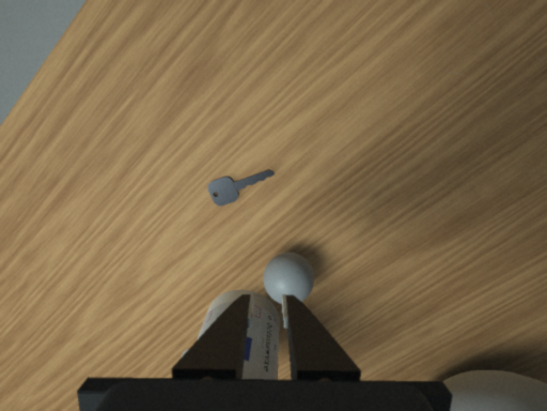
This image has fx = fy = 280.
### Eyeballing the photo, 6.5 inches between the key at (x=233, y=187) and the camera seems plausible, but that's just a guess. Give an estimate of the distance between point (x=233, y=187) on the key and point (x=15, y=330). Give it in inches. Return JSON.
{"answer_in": 10.7}

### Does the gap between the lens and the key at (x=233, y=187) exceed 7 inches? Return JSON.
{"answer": true}

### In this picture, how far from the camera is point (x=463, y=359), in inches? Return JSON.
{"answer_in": 10.6}

